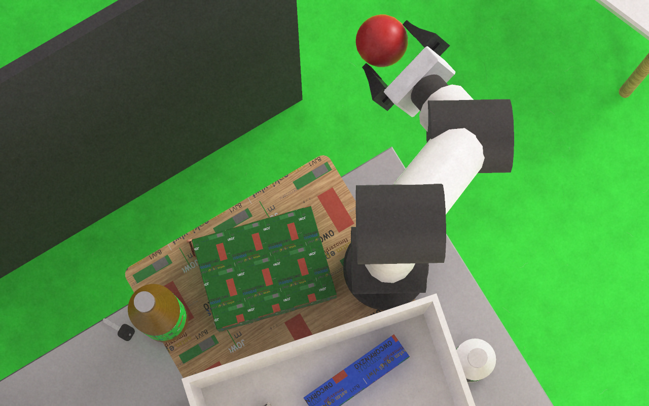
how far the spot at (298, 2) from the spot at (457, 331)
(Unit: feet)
4.1
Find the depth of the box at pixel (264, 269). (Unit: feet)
8.2
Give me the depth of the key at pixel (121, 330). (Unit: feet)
8.3
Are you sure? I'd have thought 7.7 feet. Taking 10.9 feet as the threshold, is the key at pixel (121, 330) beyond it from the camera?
no
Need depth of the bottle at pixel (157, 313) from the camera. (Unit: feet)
7.6
